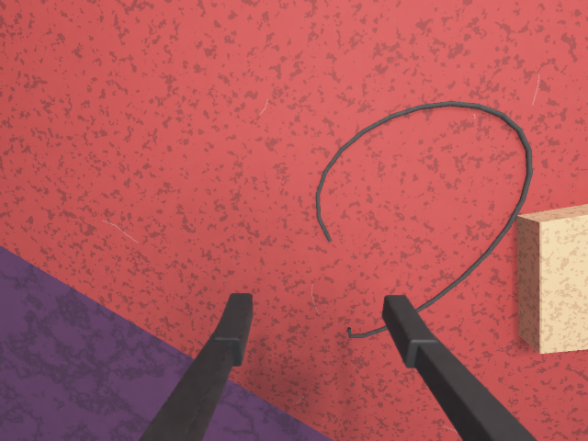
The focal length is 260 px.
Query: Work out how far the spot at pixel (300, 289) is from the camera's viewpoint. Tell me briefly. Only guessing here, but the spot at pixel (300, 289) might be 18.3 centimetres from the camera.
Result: Roughly 24.4 centimetres from the viewpoint.
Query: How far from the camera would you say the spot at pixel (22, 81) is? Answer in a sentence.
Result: The camera is 22.2 centimetres from the spot at pixel (22, 81).
